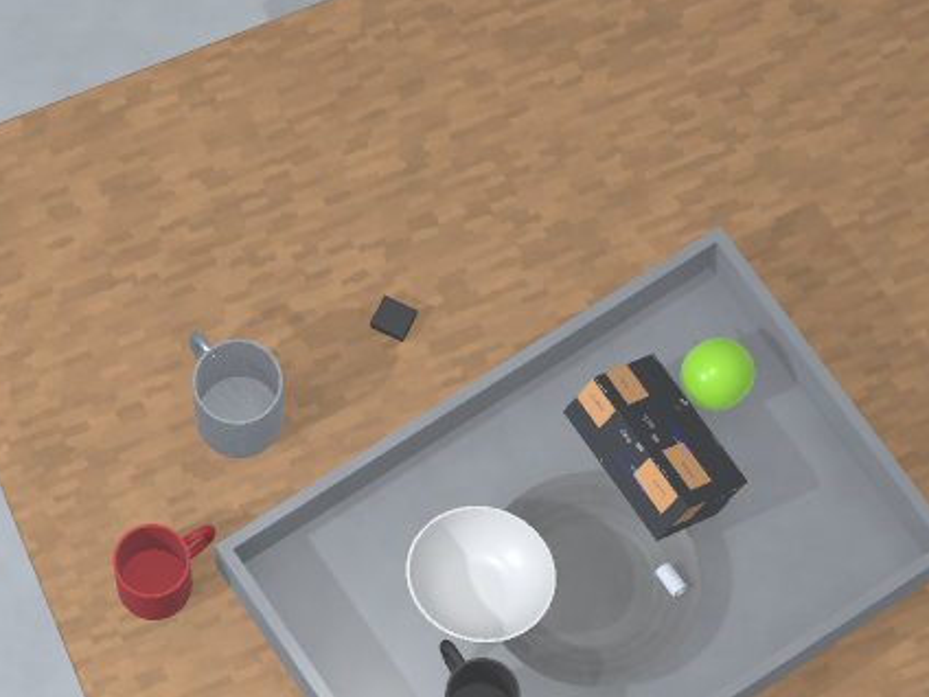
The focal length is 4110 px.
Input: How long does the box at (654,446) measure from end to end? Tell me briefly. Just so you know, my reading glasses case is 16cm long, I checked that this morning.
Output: 17cm end to end.
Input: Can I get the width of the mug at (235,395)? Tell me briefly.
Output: Around 9cm across.
